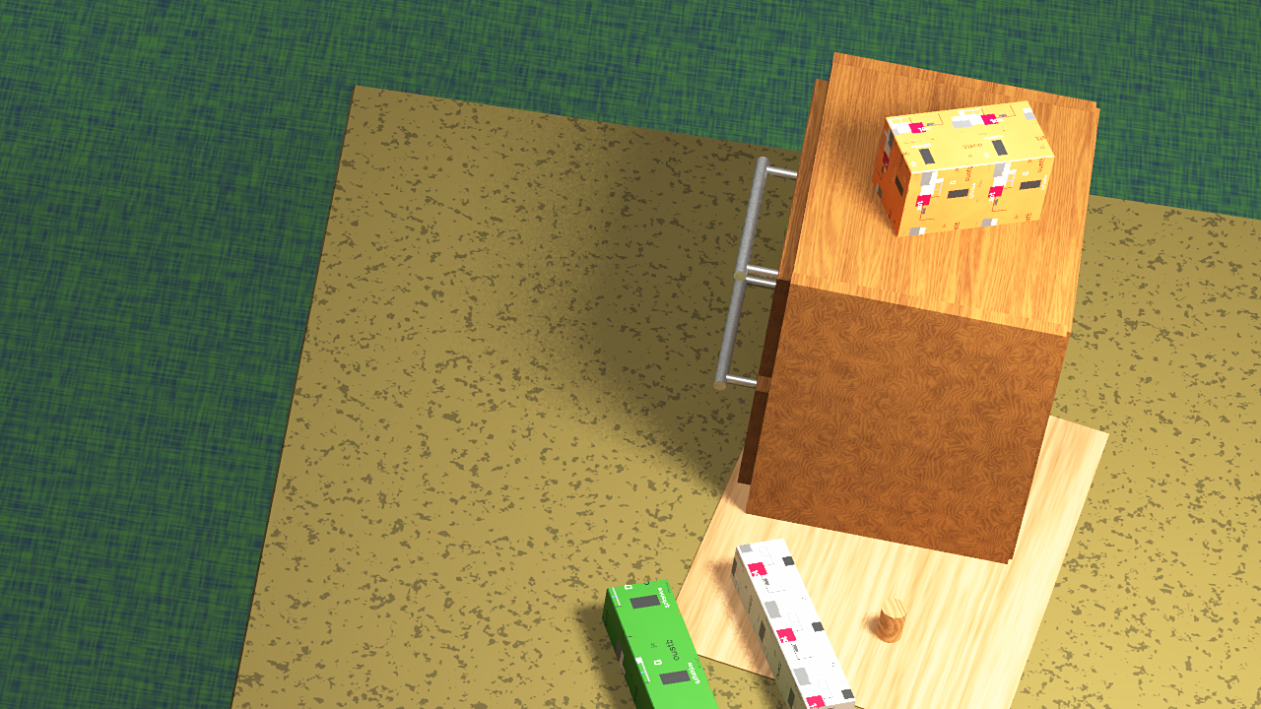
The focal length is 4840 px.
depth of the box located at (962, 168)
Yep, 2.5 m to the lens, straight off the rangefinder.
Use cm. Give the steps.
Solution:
Depth ≈ 250.0 cm (as stated)
No estimate is needed, so the answer is 250.0 cm.
